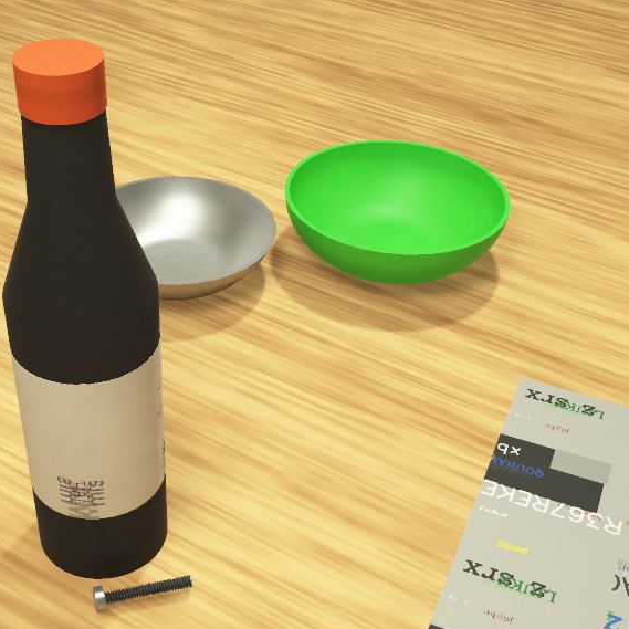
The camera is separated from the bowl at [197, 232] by 680 millimetres.
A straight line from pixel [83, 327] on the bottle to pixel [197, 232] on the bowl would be 311 millimetres long.
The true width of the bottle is 57 millimetres.
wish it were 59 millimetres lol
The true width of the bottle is 57 millimetres.
